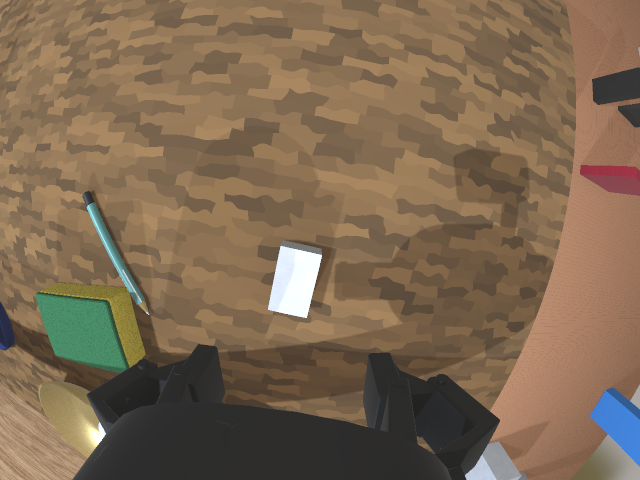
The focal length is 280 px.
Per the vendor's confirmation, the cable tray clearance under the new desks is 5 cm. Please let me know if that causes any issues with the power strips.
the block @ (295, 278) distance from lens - 20 cm
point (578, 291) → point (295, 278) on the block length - 185 cm
